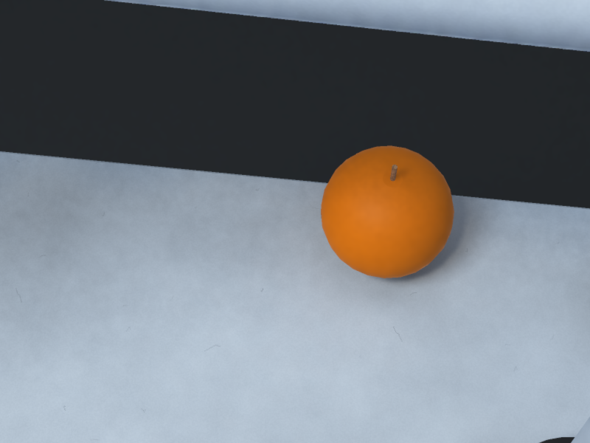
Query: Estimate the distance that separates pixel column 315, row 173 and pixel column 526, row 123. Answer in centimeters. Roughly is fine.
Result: 33 cm
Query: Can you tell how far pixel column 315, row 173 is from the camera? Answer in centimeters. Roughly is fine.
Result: 152 cm
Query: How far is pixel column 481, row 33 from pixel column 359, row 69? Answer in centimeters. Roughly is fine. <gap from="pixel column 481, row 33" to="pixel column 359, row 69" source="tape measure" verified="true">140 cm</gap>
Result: 140 cm
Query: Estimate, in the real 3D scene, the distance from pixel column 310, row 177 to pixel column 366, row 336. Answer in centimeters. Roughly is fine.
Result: 98 cm
